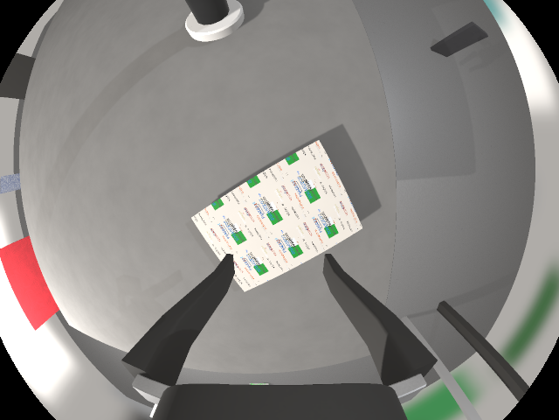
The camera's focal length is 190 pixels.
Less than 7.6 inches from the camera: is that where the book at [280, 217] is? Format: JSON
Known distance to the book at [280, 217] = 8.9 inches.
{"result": false}
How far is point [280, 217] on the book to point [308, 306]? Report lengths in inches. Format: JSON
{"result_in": 6.5}
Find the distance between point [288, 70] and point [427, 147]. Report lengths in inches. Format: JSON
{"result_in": 49.4}
